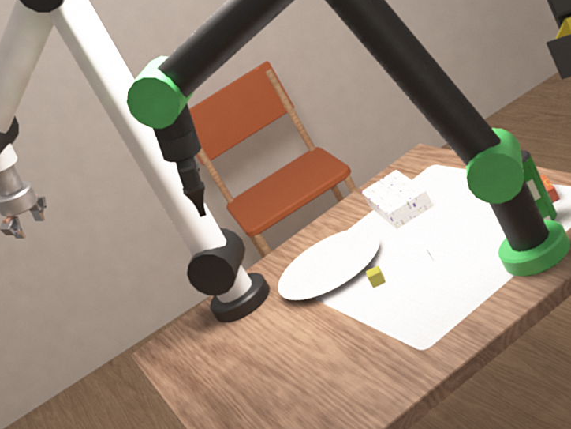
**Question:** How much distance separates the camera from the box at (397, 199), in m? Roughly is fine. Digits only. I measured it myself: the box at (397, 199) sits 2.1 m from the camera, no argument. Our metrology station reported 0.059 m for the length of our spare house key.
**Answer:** 2.1

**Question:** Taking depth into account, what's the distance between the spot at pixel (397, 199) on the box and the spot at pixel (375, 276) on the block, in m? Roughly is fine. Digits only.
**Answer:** 0.3

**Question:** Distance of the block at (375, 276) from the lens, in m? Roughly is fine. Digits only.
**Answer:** 1.9

